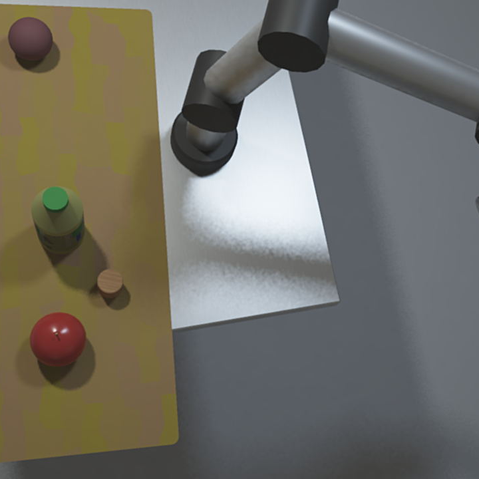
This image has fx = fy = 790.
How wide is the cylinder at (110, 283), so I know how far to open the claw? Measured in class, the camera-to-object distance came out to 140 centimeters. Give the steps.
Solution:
Depth ~ 140.0 cm (as stated)
Edges: (97, 283), (122, 283)
Apparent size = 122 - 97 = 25 px
Actual size = depth * apparent size / focal length = 140.0 * 25 / 790 = 4.4 cm
